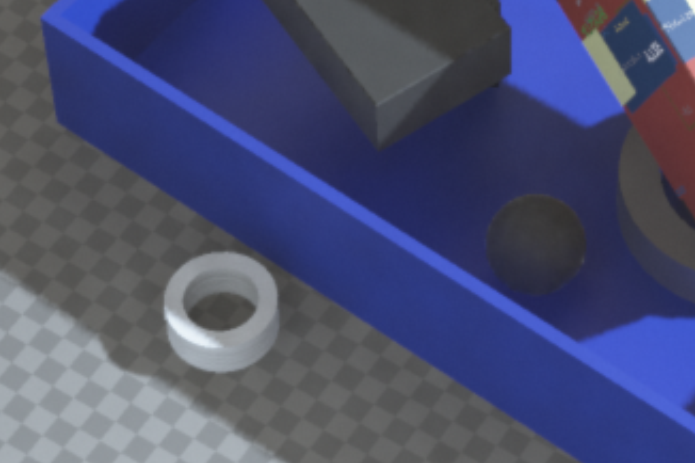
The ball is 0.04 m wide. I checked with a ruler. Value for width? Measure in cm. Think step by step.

Actual span ≈ 4.0 cm (as stated)
Answer: 4.0 cm
